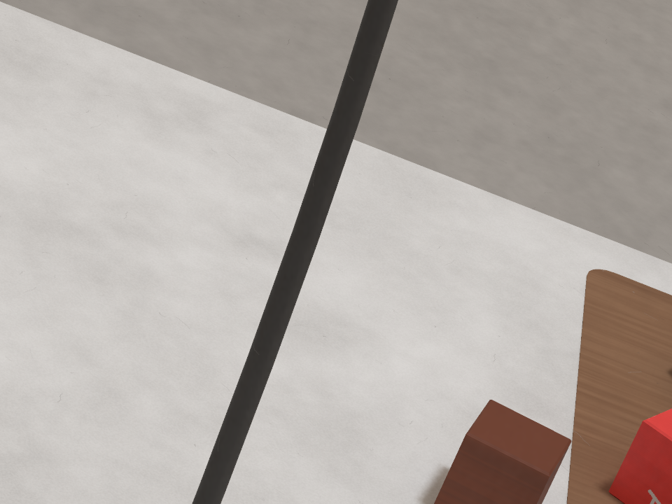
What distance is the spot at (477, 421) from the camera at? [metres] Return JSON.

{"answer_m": 1.231}

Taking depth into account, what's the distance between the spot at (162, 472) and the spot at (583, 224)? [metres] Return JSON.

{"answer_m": 2.725}

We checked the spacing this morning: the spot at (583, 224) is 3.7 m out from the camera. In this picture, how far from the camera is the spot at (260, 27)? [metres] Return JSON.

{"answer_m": 3.838}

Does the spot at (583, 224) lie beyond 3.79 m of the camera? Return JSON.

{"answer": false}

